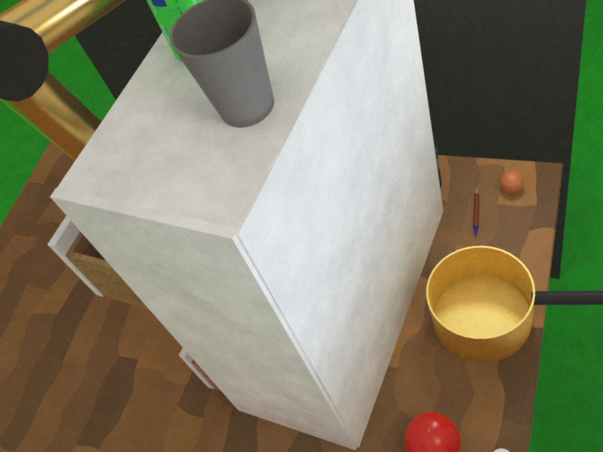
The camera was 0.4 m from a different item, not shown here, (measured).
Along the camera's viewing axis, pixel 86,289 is 1.47 m out.
